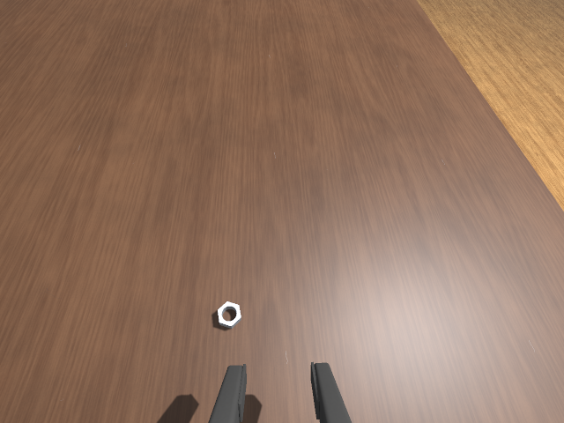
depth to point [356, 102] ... 31.4 centimetres
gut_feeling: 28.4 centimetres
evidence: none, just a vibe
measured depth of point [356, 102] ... 31.4 centimetres
